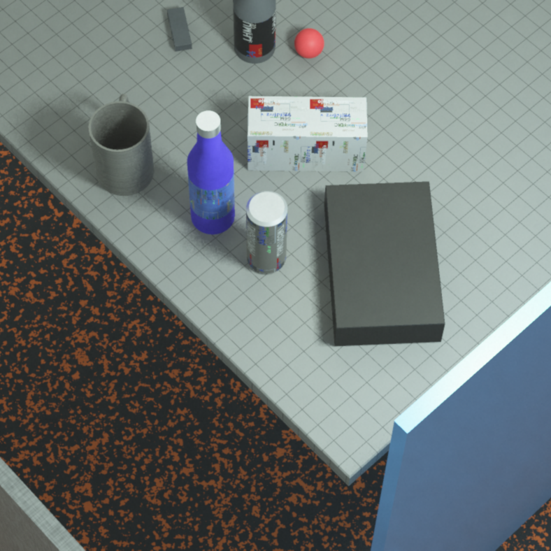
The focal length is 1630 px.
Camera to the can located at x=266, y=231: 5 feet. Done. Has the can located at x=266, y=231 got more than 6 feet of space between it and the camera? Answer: no
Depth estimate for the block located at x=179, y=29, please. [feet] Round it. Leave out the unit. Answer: 6
